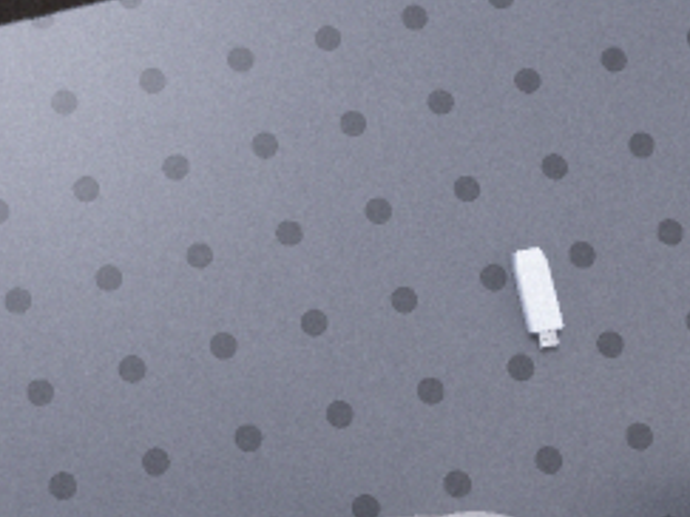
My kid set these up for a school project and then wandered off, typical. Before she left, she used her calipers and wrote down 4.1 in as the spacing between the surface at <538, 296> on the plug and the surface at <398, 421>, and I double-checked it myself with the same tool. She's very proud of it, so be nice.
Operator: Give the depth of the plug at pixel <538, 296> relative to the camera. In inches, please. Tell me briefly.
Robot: Depth: 23.9 in.
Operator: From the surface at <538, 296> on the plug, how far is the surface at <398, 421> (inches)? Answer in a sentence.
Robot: No need to estimate: it's 4.1 in.
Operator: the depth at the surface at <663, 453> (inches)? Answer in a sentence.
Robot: It's 24.4 in away.
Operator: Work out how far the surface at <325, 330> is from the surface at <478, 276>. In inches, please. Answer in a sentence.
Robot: It comes to 3.7 in.
